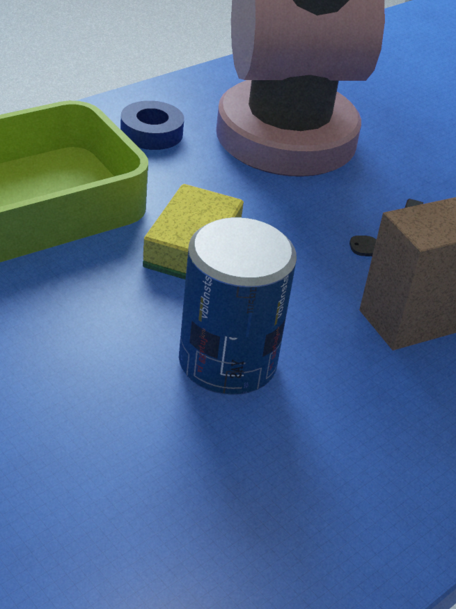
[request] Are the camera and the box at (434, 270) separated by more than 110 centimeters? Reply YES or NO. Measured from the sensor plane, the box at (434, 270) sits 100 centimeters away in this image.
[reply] NO
